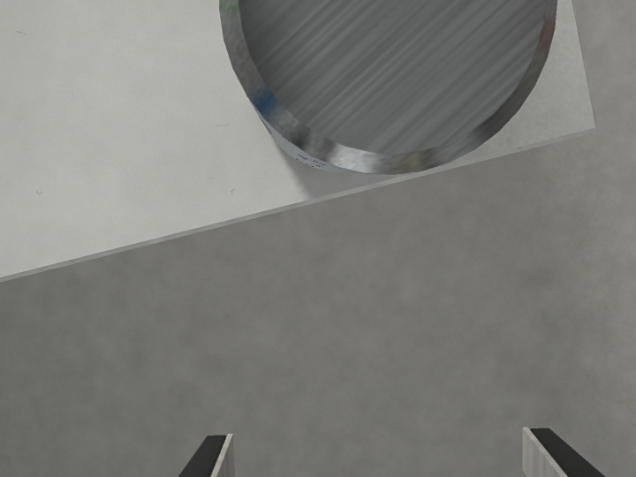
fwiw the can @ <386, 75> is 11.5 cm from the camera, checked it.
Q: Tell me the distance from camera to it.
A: The answer is 11.5 cm.
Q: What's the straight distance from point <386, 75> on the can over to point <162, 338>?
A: 116.1 cm
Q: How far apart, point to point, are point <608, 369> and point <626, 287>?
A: 17.5 cm
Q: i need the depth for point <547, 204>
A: 121 cm from the camera.
